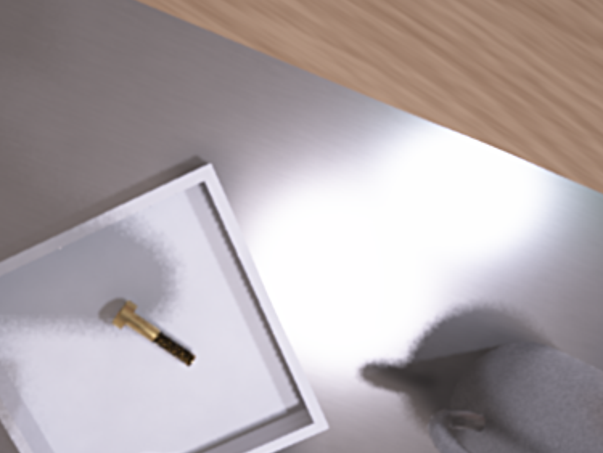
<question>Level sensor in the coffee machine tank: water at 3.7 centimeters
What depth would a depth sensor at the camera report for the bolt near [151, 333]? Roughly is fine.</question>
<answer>Around 23 centimeters.</answer>
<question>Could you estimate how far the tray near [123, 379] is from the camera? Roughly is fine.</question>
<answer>Around 24 centimeters.</answer>
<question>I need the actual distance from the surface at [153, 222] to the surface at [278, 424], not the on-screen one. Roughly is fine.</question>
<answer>That's roughly 13 centimeters.</answer>
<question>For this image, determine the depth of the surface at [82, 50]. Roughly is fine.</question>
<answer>The camera is 23 centimeters from the surface at [82, 50].</answer>
